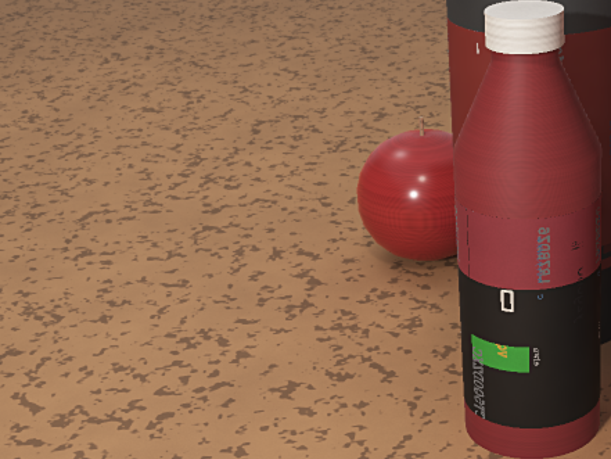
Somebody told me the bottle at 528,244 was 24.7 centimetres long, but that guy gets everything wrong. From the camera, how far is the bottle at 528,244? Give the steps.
Actual size ≈ 18.6 cm
Endpoints: (527, 0), (527, 458)
Apparent size = 458 - 0 = 458 px
Focal length ≈ 1300 px
Distance from the camera = focal length · actual size / apparent size = 1300 · 18.6 / 458 = 52.8 cm
